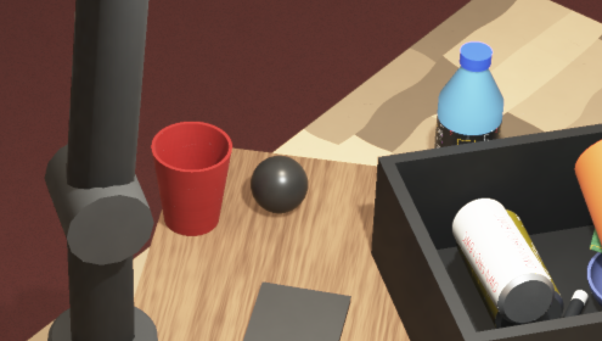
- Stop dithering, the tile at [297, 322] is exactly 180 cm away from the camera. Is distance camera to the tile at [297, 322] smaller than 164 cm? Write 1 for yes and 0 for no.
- 0
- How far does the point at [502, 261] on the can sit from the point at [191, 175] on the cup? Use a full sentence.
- The straight-line distance between the point at [191, 175] on the cup and the point at [502, 261] on the can is 27 cm.
